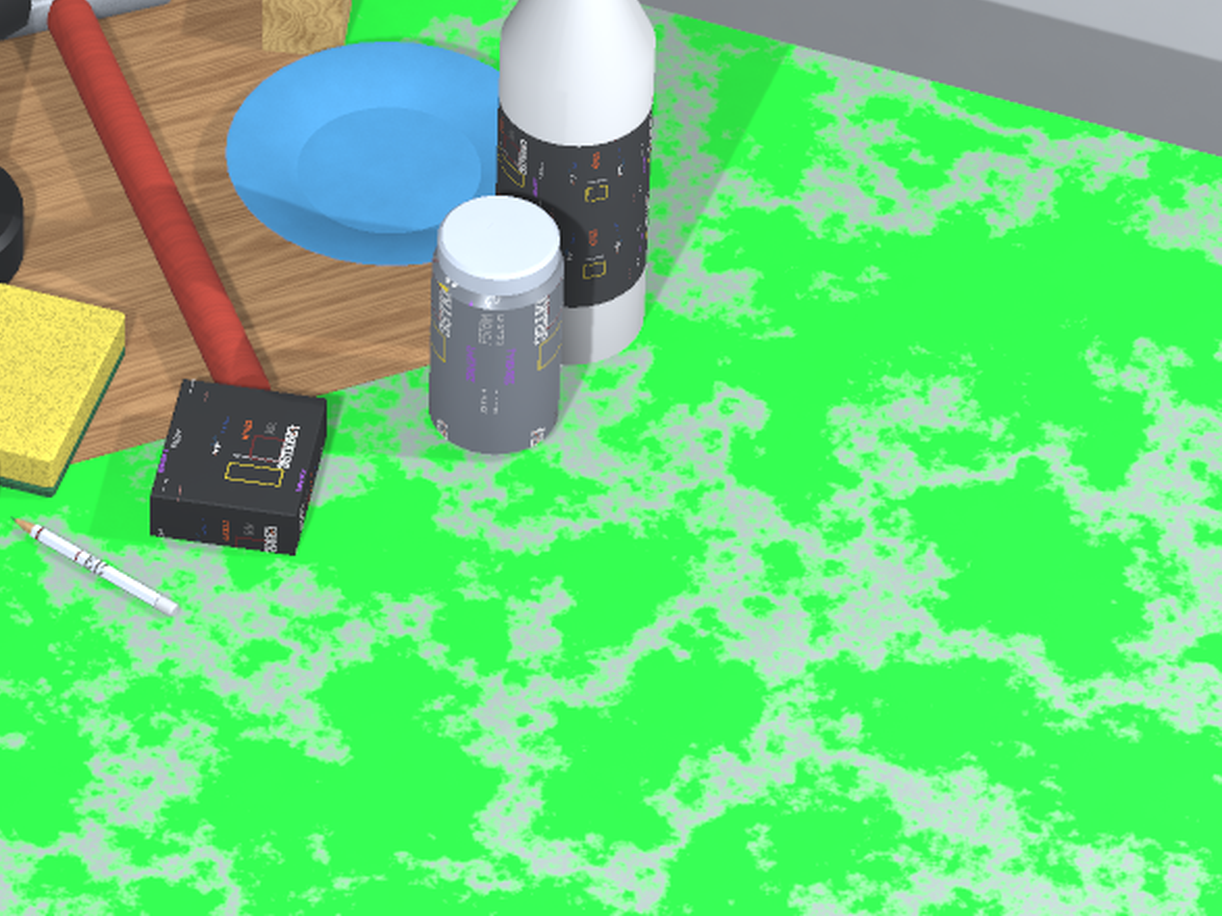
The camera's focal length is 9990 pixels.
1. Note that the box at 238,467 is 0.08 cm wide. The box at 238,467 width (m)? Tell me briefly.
About 0.08 m, going by the photo. Is 0.08 cm a typo?
